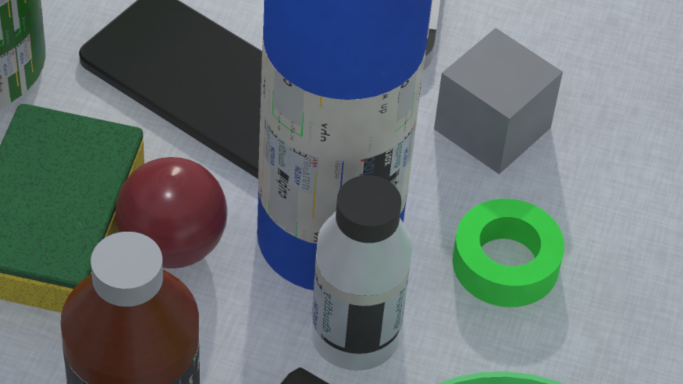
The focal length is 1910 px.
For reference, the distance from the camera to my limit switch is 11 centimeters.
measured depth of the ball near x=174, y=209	94.5 centimeters.
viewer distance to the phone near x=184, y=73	105.9 centimeters.
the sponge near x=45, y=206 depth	96.8 centimeters.
